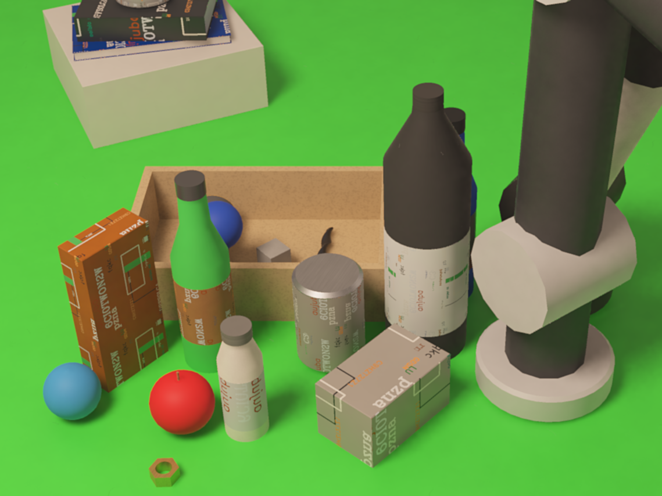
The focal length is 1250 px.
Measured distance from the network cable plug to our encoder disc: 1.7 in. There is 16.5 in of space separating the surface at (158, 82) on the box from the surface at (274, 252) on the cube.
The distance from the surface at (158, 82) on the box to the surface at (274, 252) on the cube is 16.5 in.
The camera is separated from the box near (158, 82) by 75.6 in.
